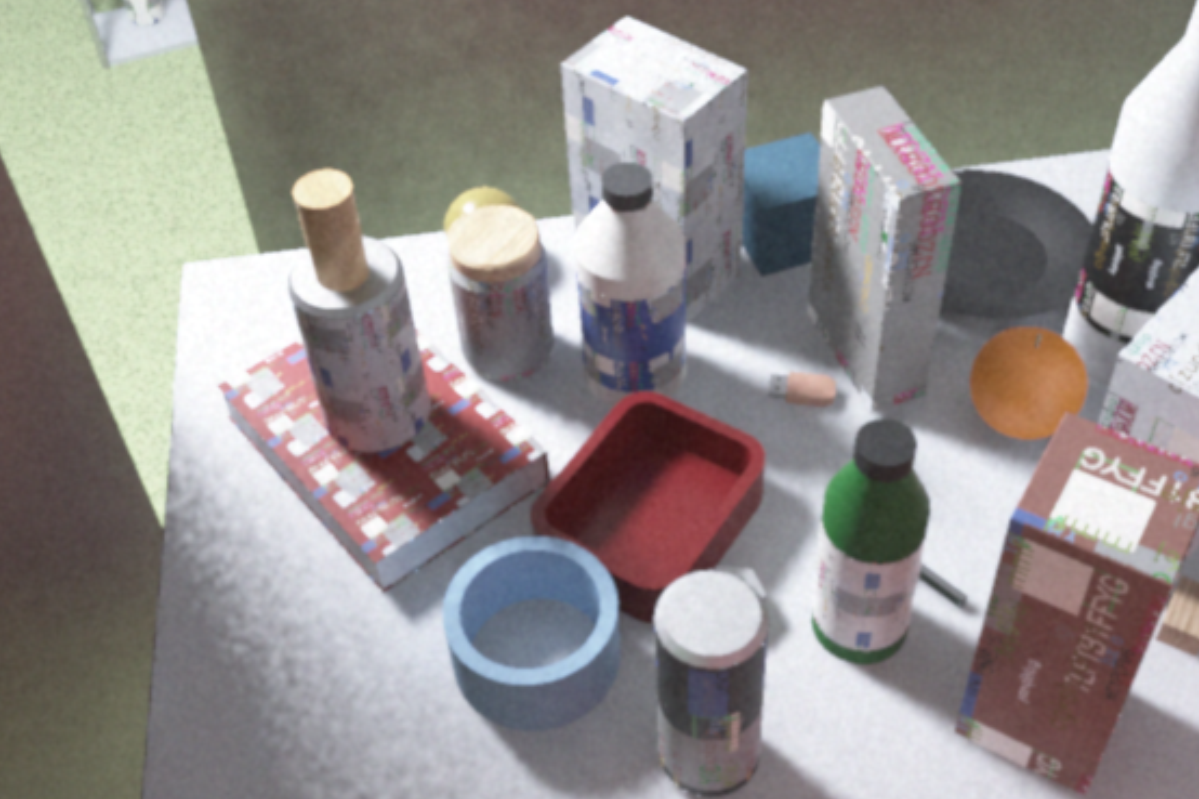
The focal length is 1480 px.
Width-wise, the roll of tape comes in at 90 mm.
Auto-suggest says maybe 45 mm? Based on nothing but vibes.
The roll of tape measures 90 mm across.
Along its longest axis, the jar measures 115 mm.
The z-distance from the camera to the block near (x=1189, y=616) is 809 mm.
